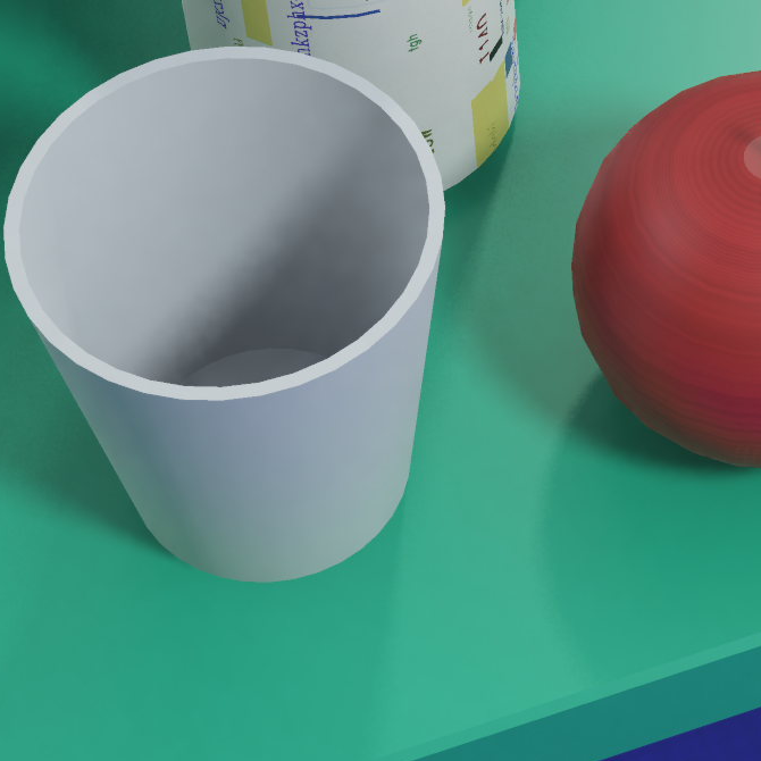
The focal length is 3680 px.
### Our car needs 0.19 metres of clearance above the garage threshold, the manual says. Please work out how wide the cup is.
0.081 metres

